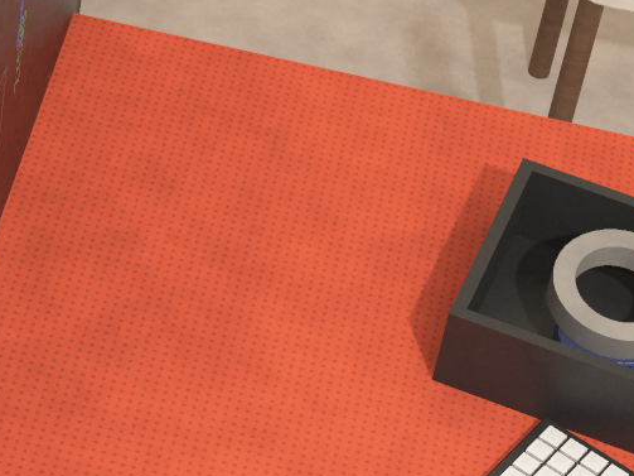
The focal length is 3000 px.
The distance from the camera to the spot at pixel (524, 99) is 3.77 meters.
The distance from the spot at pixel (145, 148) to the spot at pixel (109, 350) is 0.24 meters.
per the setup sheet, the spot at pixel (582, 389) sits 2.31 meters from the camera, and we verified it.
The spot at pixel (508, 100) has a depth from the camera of 3.77 meters.
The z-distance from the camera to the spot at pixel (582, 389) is 2.31 meters.
